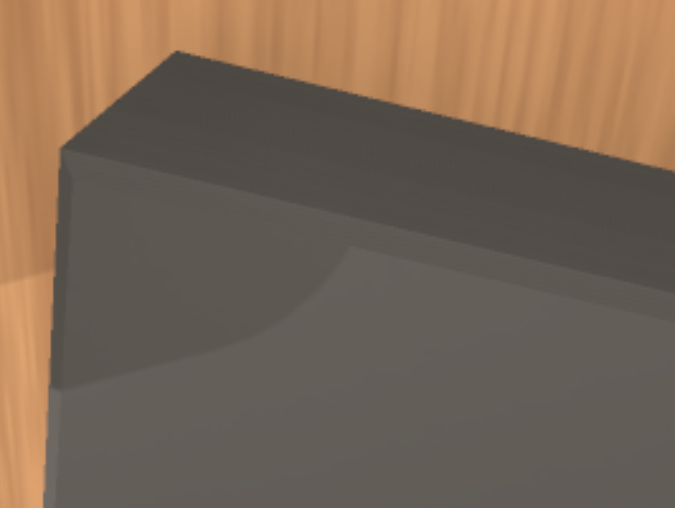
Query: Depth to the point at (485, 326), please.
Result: 7 cm
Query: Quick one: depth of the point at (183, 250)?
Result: 7.1 cm
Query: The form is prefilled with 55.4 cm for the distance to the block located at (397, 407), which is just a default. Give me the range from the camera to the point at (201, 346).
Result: 7.3 cm
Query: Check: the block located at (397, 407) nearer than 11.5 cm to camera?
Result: Yes
